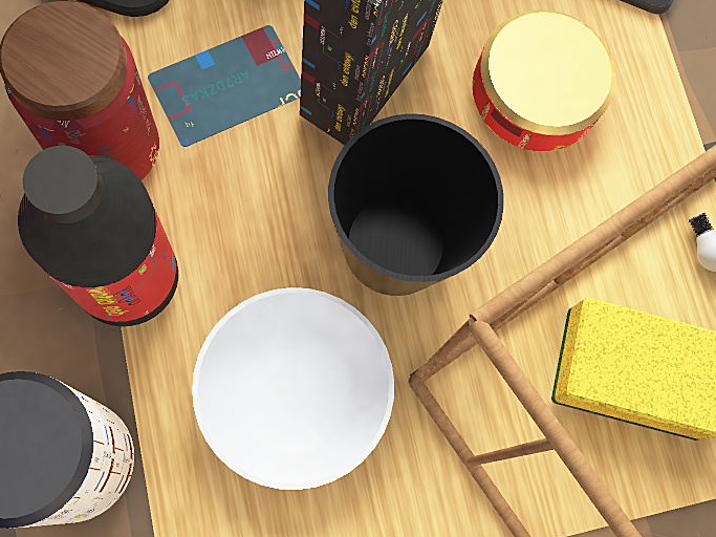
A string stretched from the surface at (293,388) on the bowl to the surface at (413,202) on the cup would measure 13.5 cm.
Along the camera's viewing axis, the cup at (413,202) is 55.7 cm out.
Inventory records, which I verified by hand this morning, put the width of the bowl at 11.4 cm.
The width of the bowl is 11.4 cm.
